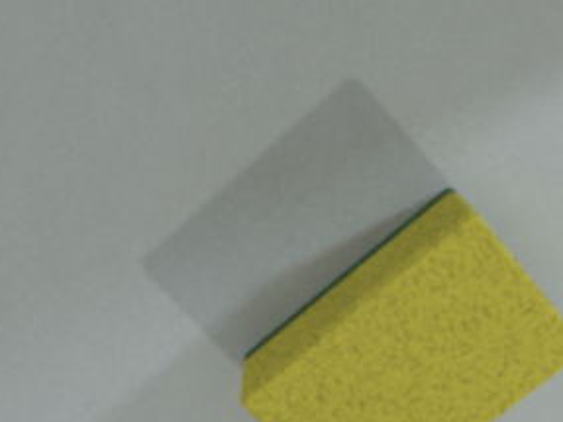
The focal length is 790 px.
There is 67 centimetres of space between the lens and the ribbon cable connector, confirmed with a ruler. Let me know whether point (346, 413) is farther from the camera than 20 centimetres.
yes
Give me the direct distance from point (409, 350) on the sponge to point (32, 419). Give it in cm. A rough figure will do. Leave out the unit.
14
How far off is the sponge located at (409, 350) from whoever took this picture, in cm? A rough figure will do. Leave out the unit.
24
